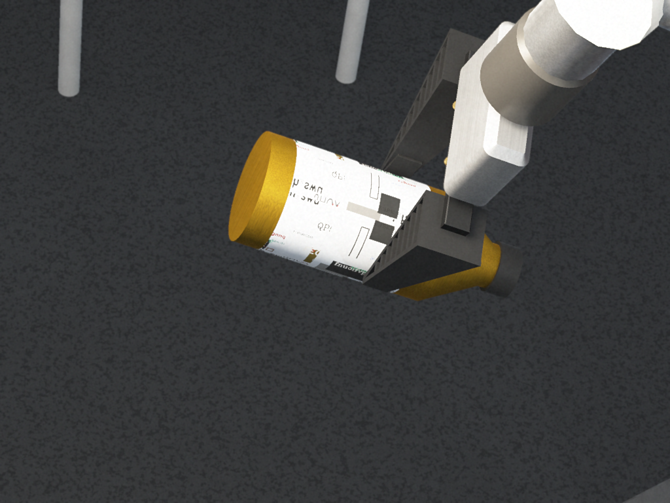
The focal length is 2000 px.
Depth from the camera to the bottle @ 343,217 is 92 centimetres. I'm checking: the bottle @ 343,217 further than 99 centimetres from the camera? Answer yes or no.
No.
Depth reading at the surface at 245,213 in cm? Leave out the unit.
93
